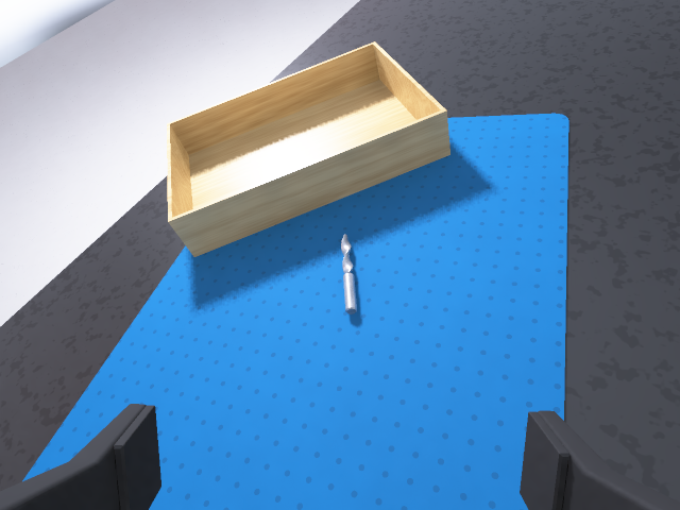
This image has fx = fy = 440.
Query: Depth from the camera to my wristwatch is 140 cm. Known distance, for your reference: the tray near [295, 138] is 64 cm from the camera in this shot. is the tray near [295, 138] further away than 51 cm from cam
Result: Yes
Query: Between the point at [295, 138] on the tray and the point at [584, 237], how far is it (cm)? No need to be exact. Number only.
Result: 40
